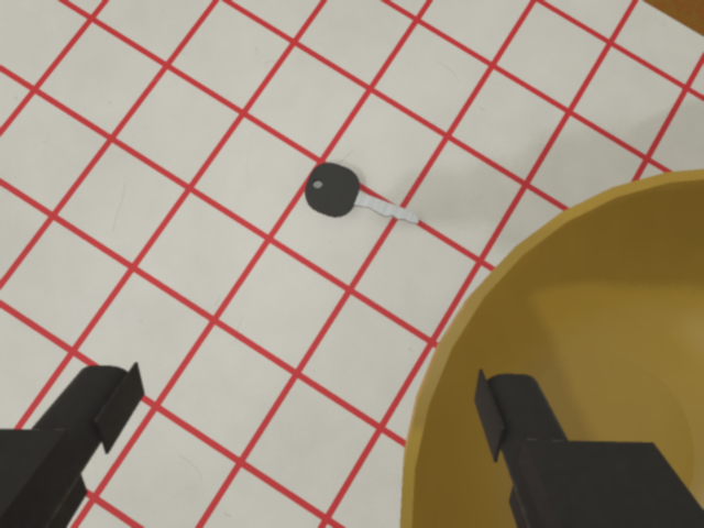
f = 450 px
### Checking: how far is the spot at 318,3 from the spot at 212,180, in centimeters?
approximately 9.6 cm

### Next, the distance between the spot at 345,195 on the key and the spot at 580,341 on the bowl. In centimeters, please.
approximately 11.5 cm

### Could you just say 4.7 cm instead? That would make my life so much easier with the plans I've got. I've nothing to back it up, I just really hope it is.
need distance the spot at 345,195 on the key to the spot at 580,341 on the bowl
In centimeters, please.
approximately 11.5 cm

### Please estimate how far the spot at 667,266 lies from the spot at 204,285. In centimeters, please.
approximately 18 cm

